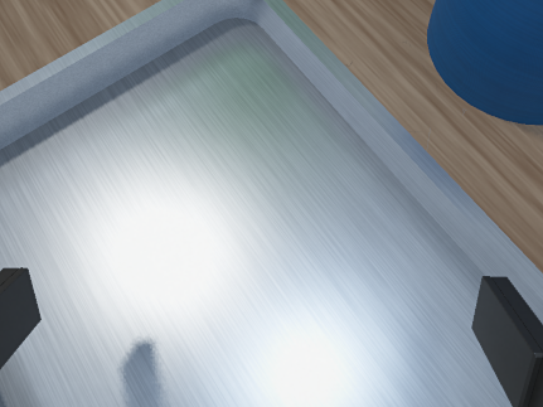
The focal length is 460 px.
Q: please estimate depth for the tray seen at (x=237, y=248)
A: Roughly 149 mm.
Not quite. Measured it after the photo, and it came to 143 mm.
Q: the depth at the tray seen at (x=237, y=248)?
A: 143 mm from the camera.
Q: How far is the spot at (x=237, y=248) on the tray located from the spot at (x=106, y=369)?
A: It comes to 51 mm.
